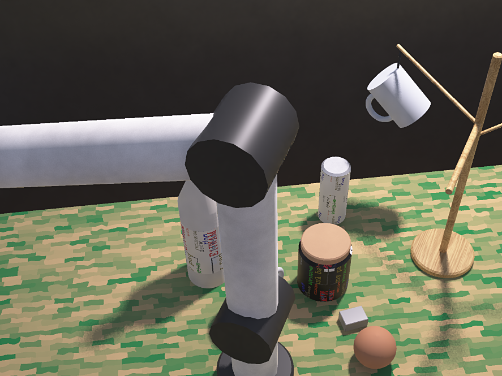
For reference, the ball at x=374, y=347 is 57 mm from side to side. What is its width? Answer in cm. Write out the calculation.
Actual size ≈ 5.7 cm (as stated)
Answer: 5.7 cm
